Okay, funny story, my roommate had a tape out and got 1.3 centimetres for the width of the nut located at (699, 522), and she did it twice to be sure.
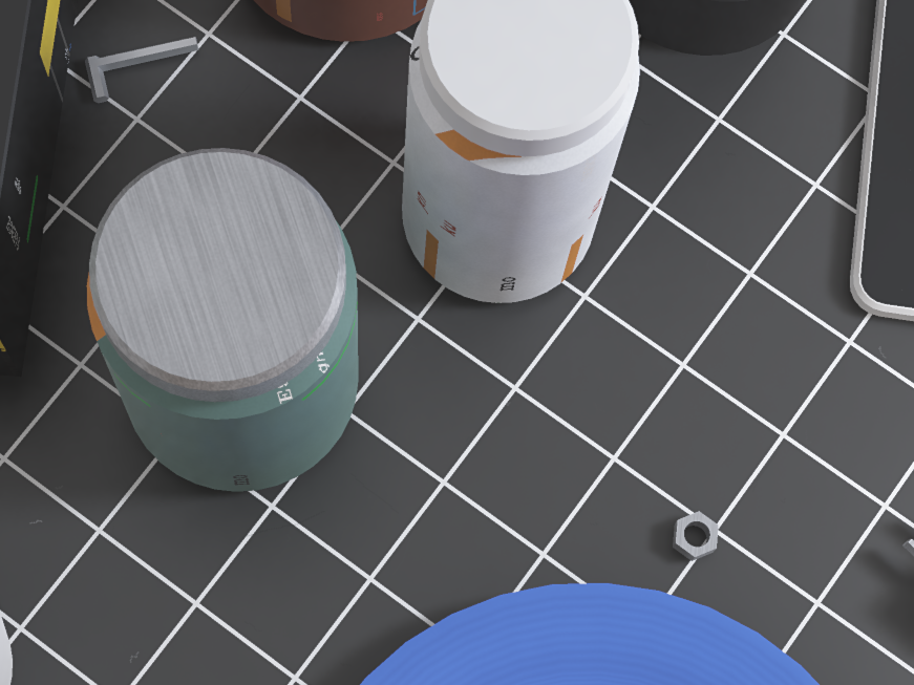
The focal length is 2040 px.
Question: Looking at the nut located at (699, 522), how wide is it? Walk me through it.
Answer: Physical size = 1.3 cm, as given
There's nothing to calculate: the width is 1.3 cm.
